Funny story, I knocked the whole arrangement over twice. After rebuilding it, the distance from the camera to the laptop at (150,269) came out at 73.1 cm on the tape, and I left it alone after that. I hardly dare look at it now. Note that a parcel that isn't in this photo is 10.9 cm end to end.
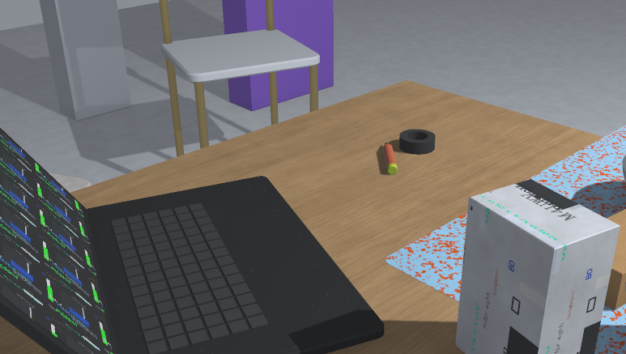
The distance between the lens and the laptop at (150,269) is 73.1 cm.
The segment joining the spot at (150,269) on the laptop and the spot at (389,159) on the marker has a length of 39 cm.
